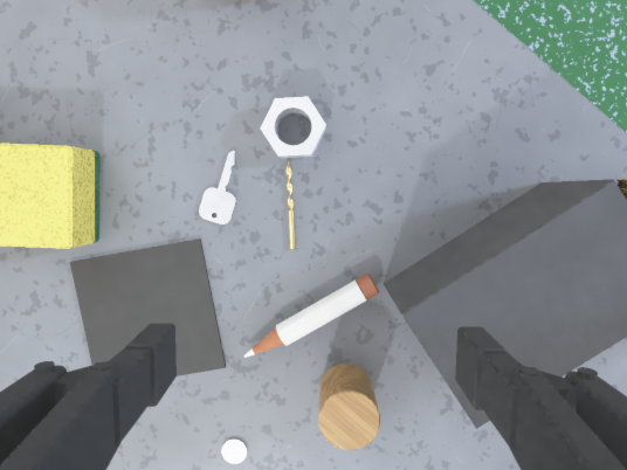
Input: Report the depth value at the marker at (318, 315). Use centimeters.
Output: 33.1 centimeters
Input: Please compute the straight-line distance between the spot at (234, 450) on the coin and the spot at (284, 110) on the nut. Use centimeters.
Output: 25.1 centimeters
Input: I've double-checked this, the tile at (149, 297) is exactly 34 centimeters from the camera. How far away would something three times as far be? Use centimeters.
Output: 102 centimeters
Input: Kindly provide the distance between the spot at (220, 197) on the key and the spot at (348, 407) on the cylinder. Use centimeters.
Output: 16.3 centimeters
